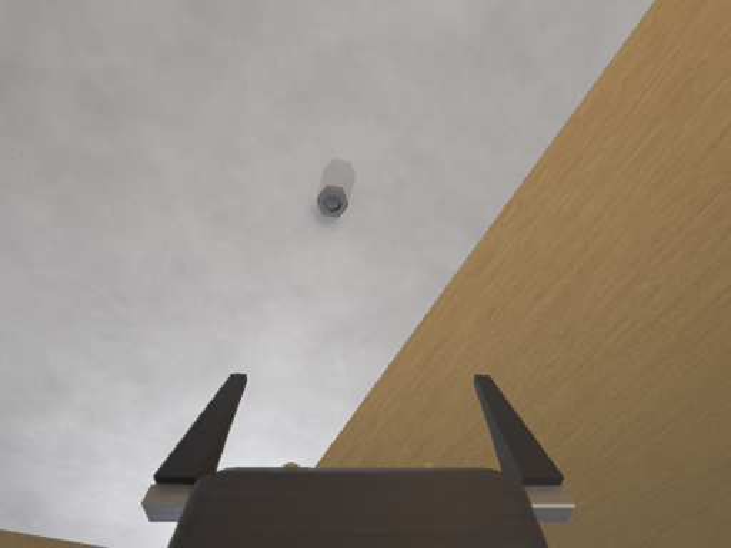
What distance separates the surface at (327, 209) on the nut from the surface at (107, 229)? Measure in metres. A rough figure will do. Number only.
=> 0.21
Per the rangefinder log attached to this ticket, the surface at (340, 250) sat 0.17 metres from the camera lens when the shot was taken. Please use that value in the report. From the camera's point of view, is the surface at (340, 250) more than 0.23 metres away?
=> nope
